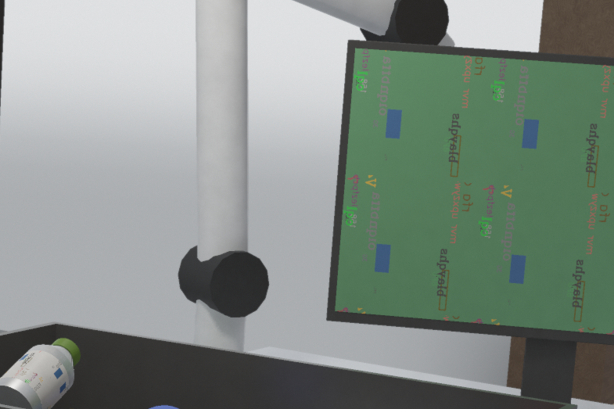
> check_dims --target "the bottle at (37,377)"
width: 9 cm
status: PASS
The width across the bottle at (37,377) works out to 9 cm.
